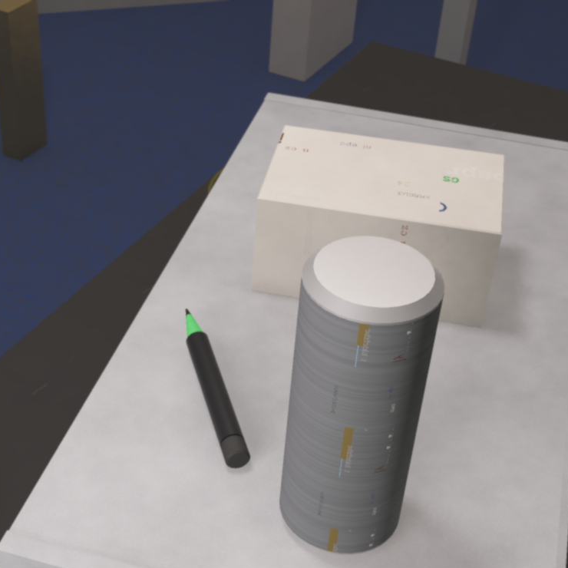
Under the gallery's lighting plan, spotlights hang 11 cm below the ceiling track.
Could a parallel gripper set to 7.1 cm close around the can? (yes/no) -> yes
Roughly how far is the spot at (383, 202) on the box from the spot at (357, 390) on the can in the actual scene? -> 19.4 cm
